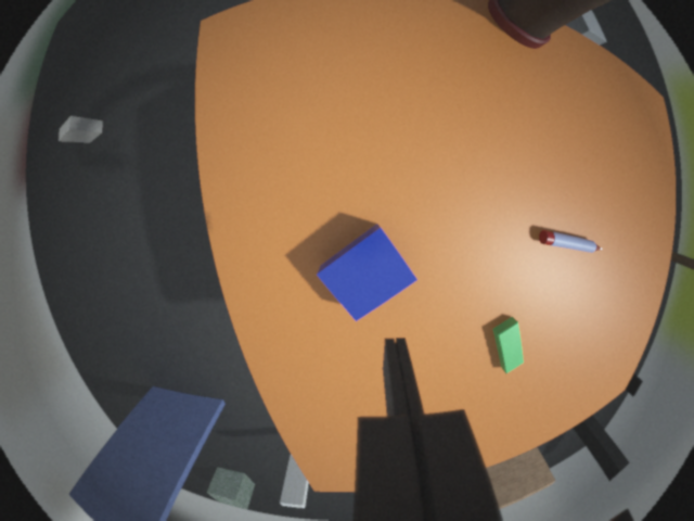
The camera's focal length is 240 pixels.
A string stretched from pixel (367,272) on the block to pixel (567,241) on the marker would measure 245 millimetres.
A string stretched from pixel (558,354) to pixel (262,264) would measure 451 millimetres.
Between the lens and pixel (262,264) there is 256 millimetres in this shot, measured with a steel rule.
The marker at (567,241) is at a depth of 221 millimetres.
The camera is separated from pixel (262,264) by 256 millimetres.
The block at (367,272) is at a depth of 223 millimetres.
